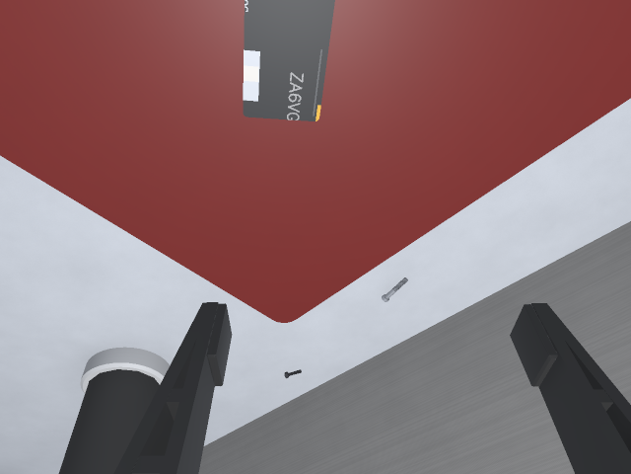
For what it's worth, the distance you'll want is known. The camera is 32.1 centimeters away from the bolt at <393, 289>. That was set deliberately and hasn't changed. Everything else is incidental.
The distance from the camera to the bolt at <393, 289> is 32.1 centimeters.
